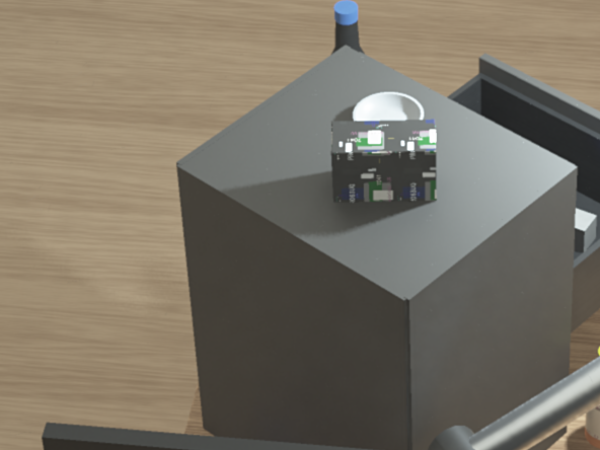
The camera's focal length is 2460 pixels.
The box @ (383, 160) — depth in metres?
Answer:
Roughly 2.63 metres.
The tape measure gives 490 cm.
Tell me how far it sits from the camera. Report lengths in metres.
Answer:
It's 4.9 metres away.
